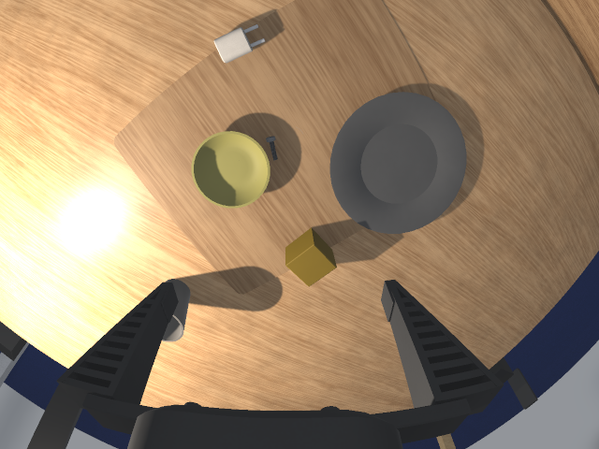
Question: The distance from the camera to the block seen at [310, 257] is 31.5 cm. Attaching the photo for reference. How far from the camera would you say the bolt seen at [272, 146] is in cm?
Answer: 29.5

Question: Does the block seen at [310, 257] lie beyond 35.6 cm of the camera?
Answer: no

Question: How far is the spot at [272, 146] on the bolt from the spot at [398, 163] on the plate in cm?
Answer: 13.4

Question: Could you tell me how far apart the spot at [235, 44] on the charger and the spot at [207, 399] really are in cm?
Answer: 57.7

